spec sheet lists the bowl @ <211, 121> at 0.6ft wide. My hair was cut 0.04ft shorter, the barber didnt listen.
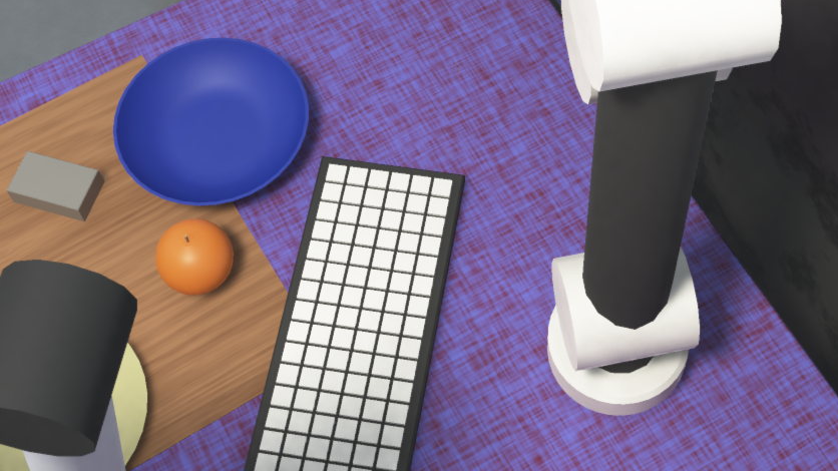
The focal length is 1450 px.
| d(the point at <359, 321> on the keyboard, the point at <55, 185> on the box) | 1ft |
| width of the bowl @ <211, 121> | 0.6ft |
